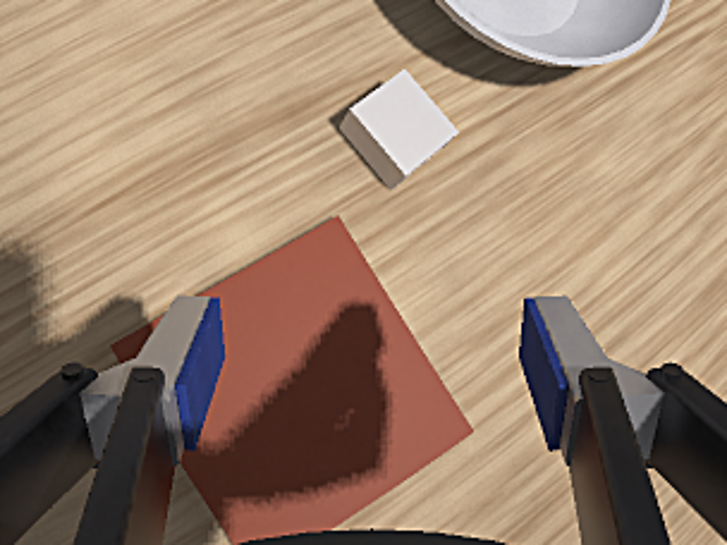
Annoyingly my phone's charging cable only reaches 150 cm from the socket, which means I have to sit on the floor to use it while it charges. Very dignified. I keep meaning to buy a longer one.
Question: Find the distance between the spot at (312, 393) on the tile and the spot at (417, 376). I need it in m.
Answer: roughly 0.038 m

